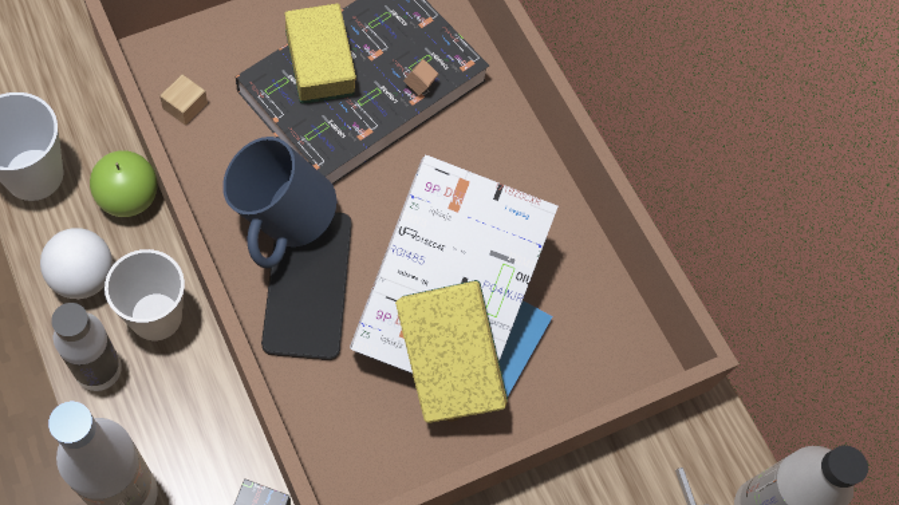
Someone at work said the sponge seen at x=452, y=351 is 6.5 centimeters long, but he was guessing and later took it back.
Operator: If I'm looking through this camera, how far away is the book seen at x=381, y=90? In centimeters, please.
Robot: 110 centimeters.
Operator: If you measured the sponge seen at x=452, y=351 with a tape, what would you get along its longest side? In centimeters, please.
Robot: 11.4 centimeters.
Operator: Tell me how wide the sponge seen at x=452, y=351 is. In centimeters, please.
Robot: 7.4 centimeters.
